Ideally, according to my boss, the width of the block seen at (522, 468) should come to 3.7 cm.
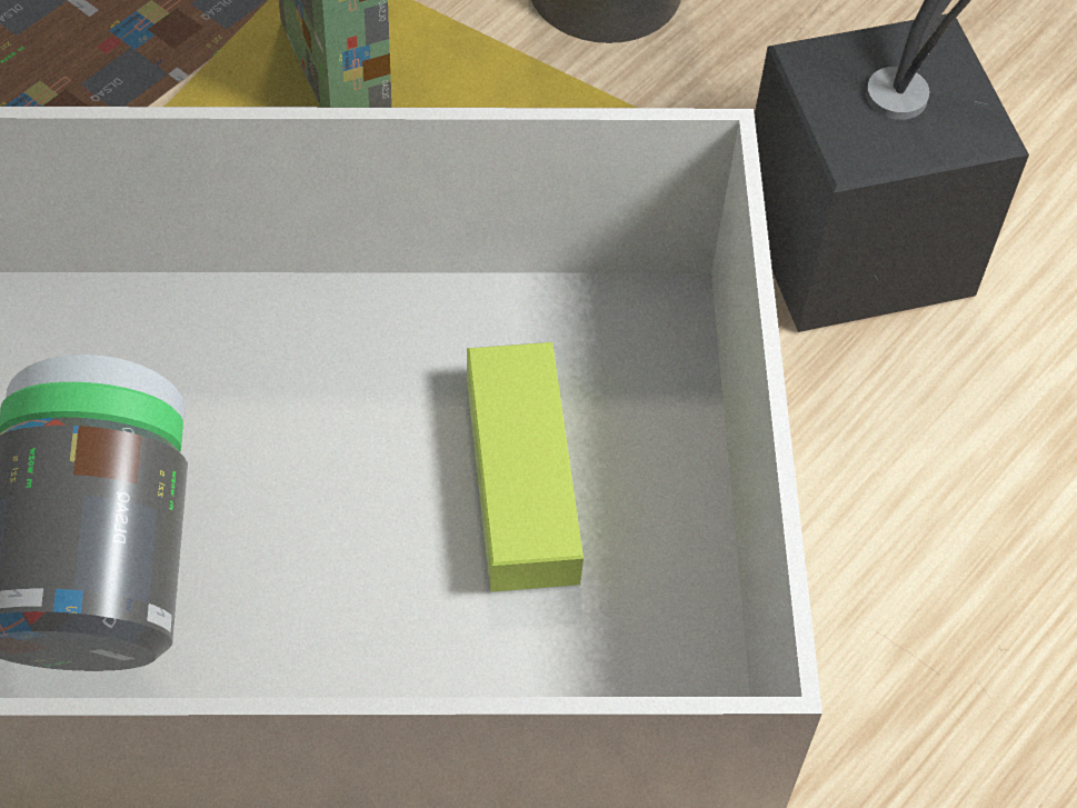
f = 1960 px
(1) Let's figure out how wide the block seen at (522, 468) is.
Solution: 4.3 cm or so.
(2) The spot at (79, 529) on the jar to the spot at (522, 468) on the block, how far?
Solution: roughly 23 cm
